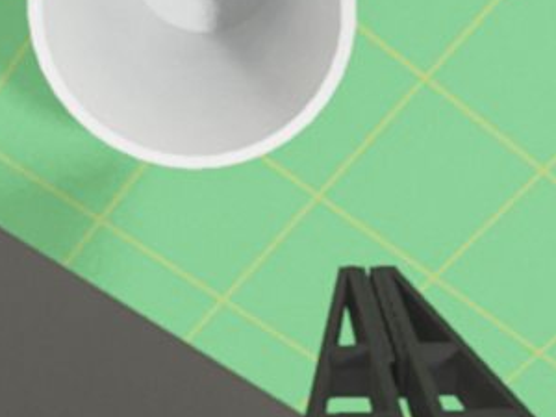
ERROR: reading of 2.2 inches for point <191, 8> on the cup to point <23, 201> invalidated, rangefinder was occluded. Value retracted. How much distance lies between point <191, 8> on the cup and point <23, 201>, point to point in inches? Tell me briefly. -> Estimated: 3.8 inches.
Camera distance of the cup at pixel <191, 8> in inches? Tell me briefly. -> 10.4 inches.
